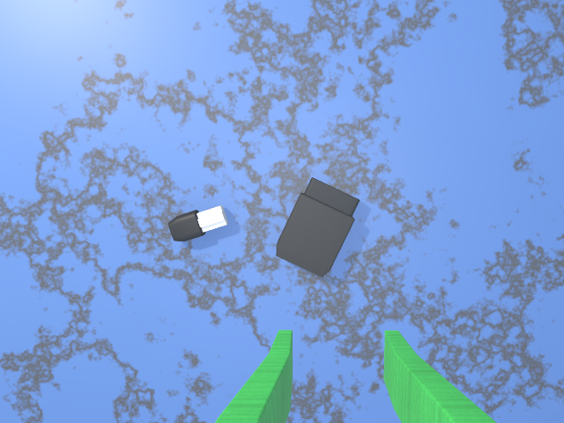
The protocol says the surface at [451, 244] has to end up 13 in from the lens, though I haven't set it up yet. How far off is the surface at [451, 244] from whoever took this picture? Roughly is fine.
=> 12 in.
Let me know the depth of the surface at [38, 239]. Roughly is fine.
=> 12 in.
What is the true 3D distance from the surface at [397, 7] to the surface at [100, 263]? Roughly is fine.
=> 9 in.
